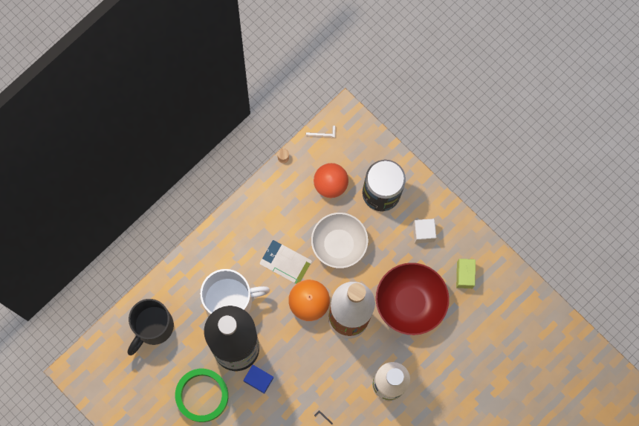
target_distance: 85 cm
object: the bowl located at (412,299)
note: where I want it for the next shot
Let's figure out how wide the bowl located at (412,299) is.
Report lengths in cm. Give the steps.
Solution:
Depth ~ 221.9 cm
Endpoints: (386, 273), (438, 324)
Apparent size = sqrt((438 - 386)**2 + (324 - 273)**2) = 73 px
Focal length ~ 1180 px
True size = depth * apparent size / focal length = 221.9 * 73 / 1180 = 13.7 cm
